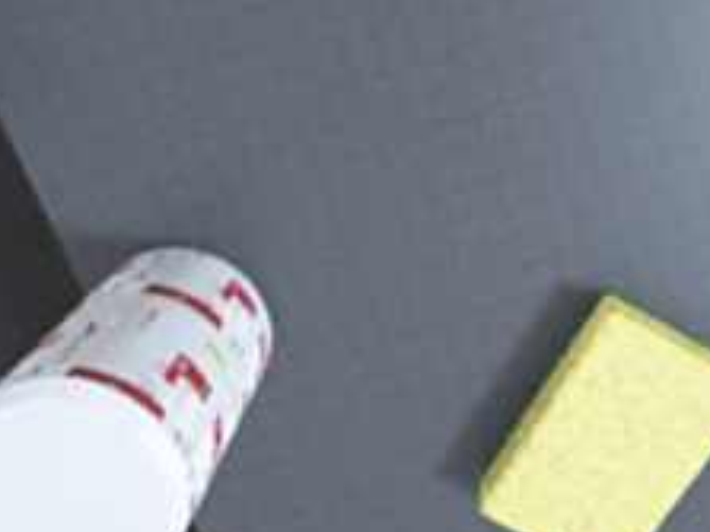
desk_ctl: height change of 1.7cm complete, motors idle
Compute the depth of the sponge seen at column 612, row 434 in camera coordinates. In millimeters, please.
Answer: 373mm
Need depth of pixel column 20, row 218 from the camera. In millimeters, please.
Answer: 1074mm
